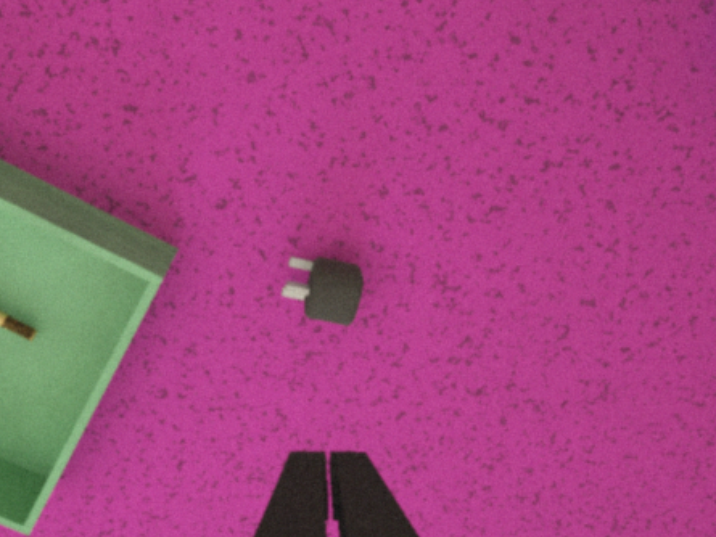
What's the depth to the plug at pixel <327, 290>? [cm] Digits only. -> 40.1
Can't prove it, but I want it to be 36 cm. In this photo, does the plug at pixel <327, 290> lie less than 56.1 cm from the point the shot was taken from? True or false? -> true
